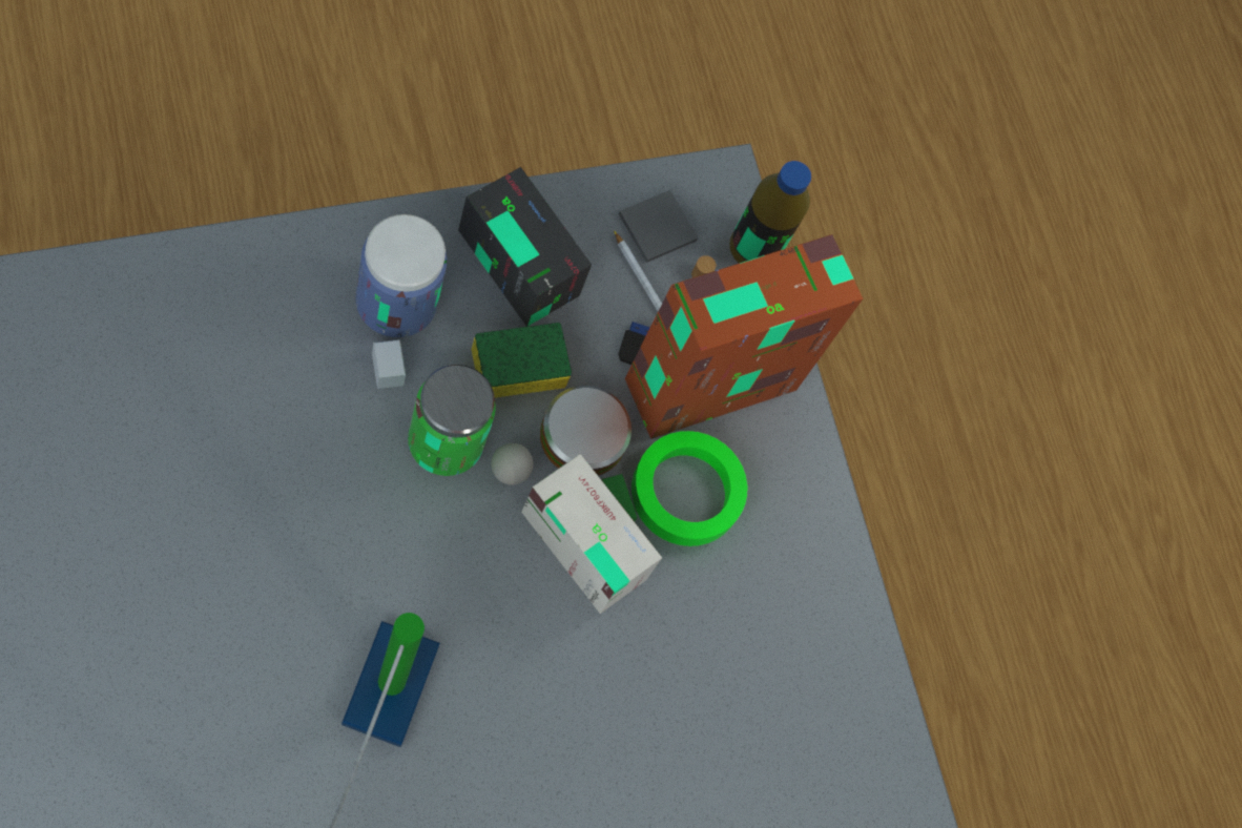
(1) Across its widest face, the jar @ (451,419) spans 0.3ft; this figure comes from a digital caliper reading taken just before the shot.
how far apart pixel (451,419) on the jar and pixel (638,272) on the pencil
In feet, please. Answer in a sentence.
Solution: The direct distance between pixel (451,419) on the jar and pixel (638,272) on the pencil works out to 1.3ft.
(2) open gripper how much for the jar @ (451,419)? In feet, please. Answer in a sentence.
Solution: The physical width of the jar @ (451,419) comes out to 0.3ft.
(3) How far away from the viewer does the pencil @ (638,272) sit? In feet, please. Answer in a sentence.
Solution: The pencil @ (638,272) sits 8.3ft from the camera.
